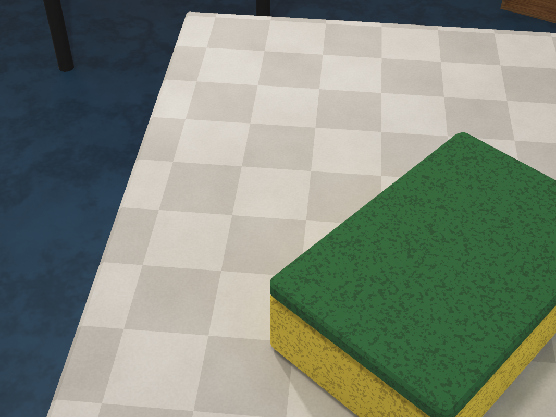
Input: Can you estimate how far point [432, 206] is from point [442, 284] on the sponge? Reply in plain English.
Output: Measured in 3D, the distance from point [442, 284] on the sponge to point [432, 206] is 1.3 inches.
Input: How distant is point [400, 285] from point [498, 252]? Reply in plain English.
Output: The vector from point [498, 252] to point [400, 285] has a length of 1.4 inches.
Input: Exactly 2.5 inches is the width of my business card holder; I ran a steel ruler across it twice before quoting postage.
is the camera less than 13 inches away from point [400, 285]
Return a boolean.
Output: true
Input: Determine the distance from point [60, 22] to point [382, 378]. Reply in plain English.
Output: Point [60, 22] and point [382, 378] are 51.1 inches apart.
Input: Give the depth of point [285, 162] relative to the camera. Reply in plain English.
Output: In camera coordinates, point [285, 162] has a depth of 12.7 inches.
